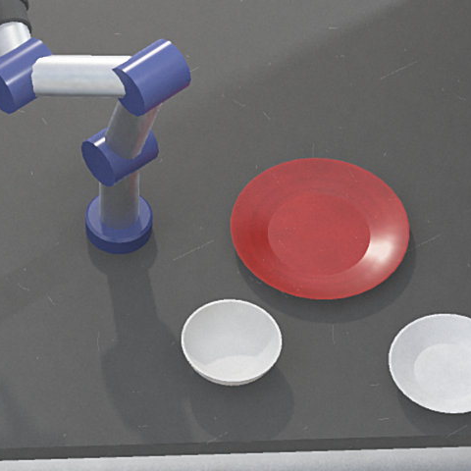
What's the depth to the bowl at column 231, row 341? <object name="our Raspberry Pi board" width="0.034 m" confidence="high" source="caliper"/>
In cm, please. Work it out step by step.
Physical size ≈ 12.6 cm
Edge pixels: (199, 309), (263, 374)
Size in the image = √((263 - 199)² + (374 - 309)²) = 91 px
Focal length ≈ 2860 px
Depth = focal length × physical size / size in the image = 2860 × 12.6 / 91 = 396.0 cm
